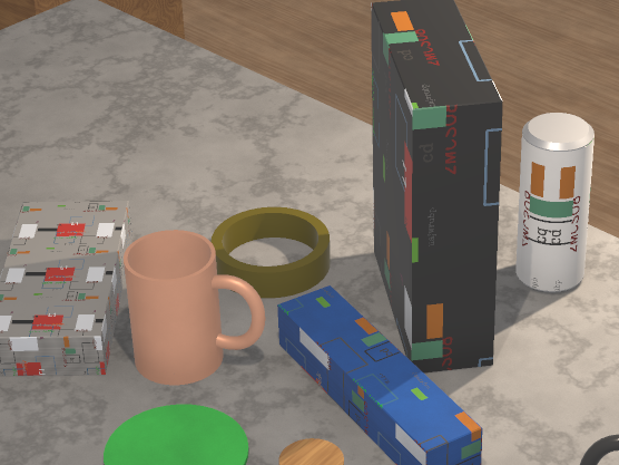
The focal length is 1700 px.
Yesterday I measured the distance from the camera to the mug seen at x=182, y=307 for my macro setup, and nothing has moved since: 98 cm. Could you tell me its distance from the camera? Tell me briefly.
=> Based on your figure, 98 cm.
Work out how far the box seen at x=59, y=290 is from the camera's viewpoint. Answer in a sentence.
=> That's 104.5 cm.
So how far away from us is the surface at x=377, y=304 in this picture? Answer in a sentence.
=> It's 107.1 cm away.
